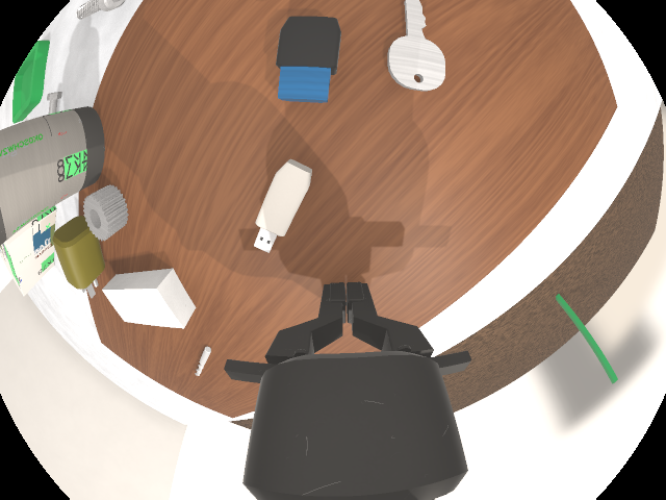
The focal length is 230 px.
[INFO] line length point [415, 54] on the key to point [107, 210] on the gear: 16.9 centimetres
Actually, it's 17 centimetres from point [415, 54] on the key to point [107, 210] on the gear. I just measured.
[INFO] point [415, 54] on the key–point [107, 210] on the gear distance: 17 centimetres
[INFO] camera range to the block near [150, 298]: 10.7 centimetres
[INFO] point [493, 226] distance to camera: 10.4 centimetres
